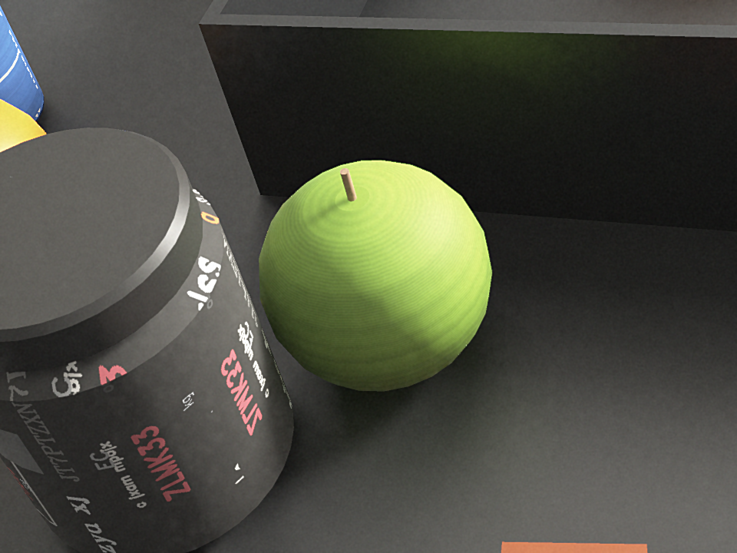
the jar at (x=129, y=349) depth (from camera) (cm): 30.2
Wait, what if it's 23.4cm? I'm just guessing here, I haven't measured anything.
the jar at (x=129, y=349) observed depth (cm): 30.2
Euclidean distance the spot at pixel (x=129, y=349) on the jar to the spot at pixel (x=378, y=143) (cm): 14.5
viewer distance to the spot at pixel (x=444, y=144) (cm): 41.1
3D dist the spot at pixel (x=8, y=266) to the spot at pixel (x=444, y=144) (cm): 15.8
